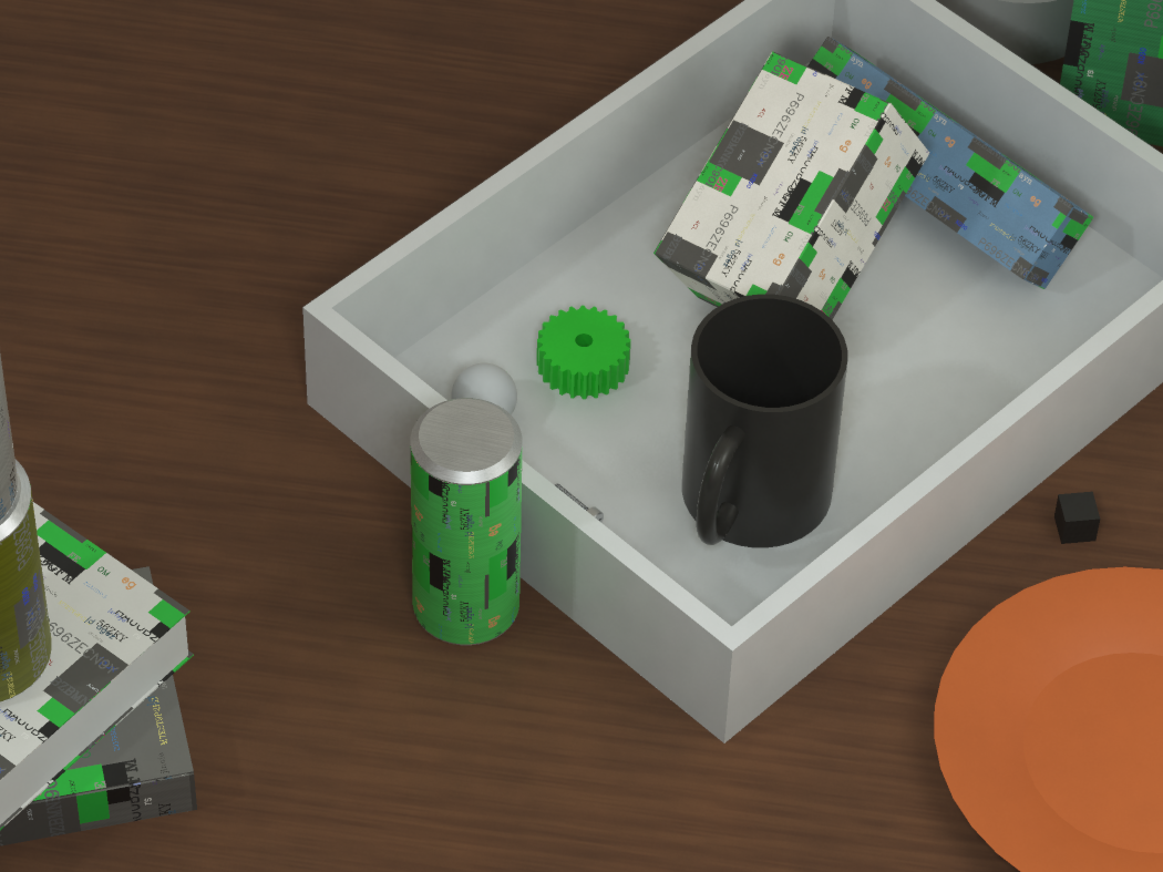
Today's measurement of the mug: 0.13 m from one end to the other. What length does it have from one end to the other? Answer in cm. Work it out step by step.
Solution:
Actual size = 13.0 cm, as given
No estimate is needed, so the answer is 13.0 cm.
